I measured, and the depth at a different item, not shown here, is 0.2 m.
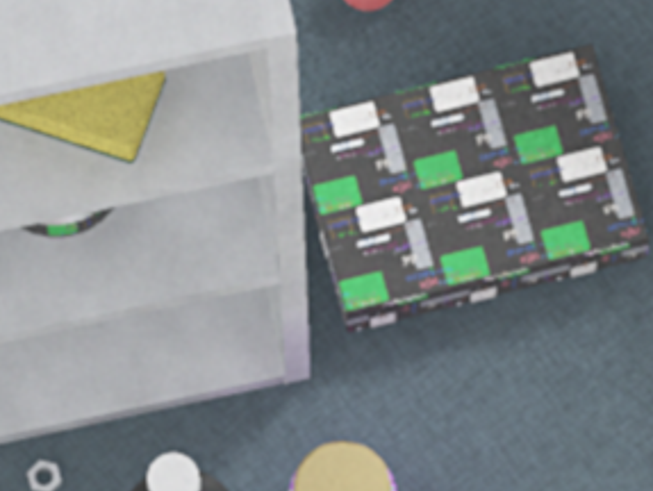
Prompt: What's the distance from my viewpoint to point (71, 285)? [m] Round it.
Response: 3.6 m.

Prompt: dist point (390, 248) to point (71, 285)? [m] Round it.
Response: 0.3 m.

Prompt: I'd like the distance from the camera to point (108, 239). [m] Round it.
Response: 3.6 m.

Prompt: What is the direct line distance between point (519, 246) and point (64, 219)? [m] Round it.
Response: 0.4 m.

